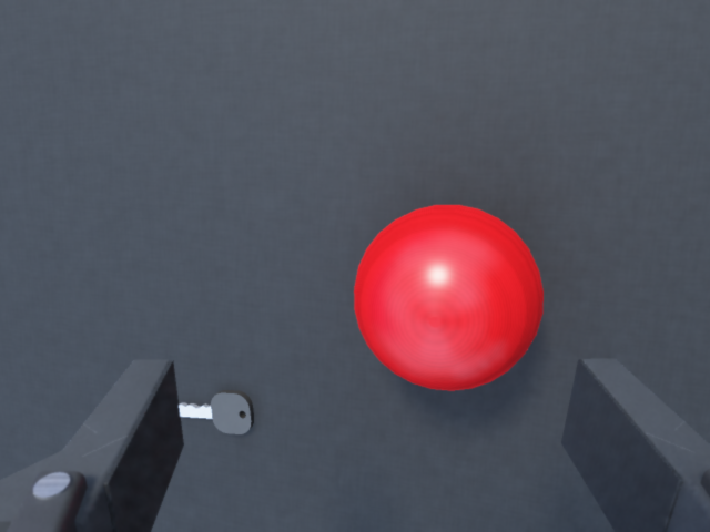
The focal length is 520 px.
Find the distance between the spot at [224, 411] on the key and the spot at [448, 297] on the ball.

roughly 15.4cm

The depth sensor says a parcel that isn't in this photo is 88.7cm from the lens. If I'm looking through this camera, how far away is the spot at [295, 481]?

roughly 26cm

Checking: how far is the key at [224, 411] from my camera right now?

roughly 25.9cm

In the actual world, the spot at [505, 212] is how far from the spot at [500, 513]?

roughly 13.6cm

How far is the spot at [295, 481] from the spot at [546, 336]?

roughly 14.2cm

